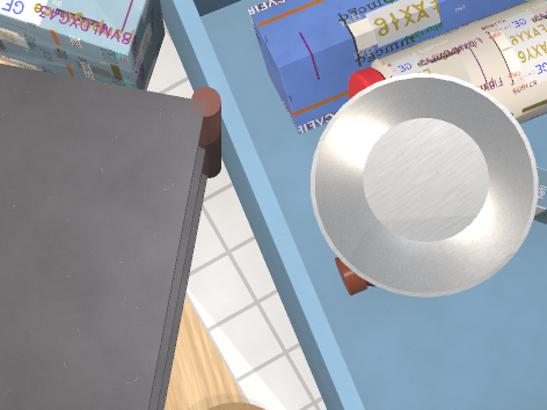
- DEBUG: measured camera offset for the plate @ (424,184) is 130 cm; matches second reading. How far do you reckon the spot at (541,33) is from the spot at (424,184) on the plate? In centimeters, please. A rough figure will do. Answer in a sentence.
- The 3D distance between the spot at (424,184) on the plate and the spot at (541,33) comes to 13 cm.
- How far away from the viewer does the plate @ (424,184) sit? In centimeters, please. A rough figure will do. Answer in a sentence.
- The camera is separated from the plate @ (424,184) by 130 cm.
